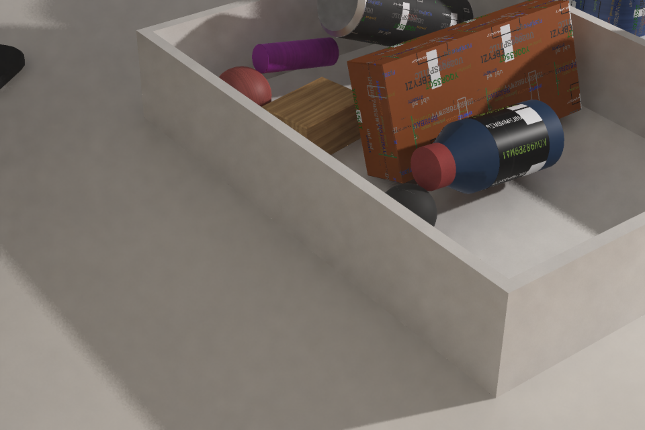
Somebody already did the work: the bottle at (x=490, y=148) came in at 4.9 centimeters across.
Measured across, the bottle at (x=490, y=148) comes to 4.9 centimeters.
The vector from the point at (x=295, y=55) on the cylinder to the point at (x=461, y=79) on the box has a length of 14.4 centimeters.
